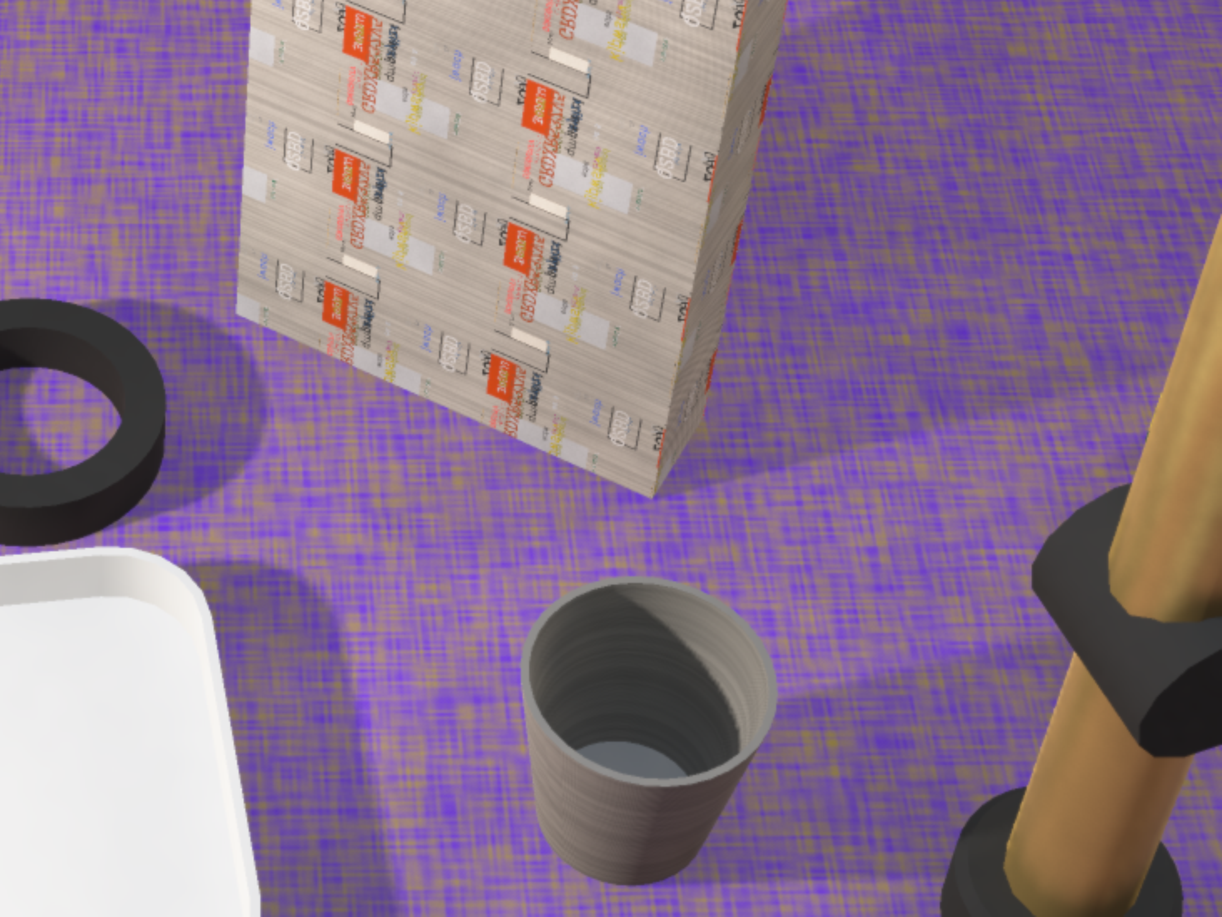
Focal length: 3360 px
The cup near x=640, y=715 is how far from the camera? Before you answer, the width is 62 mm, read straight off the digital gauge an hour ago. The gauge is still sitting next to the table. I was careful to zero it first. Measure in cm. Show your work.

Physical size = 6.2 cm, as given
Edges: (528, 743), (773, 714)
Apparent size = sqrt((773 - 528)**2 + (743 - 714)**2) = 247 px
Depth = focal length * physical size / apparent size = 3360 * 6.2 / 247 = 84.3 cm
